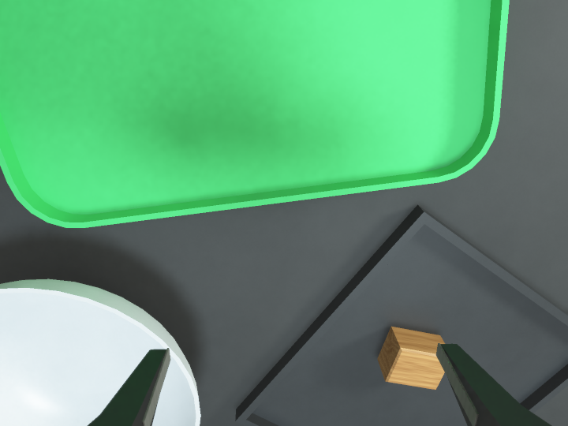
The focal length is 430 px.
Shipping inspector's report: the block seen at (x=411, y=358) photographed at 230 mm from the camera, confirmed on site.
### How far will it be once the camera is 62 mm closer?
168 mm.

